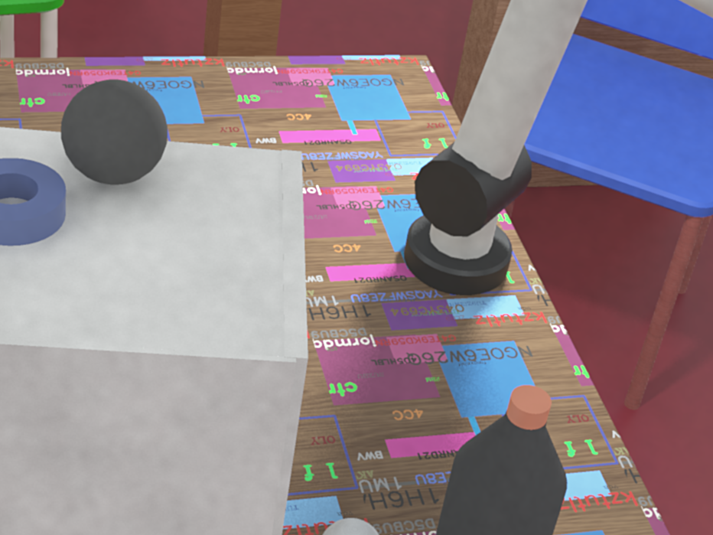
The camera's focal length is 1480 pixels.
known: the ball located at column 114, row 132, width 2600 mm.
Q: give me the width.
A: It looks closer to 65 mm, so I'd double-check that 2600 mm.
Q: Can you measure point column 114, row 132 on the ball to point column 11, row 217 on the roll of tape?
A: My estimate is 82 mm.
